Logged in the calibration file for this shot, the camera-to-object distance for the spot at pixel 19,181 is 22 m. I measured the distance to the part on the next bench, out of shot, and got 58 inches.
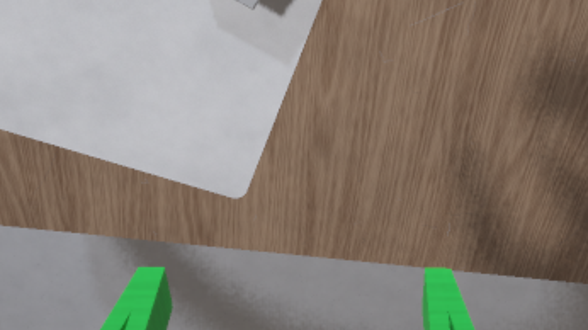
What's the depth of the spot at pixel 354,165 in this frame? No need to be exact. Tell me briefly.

20 inches or so.

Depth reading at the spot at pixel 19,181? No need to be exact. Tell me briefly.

Roughly 22 inches. The 22 m figure must have the wrong number or unit.

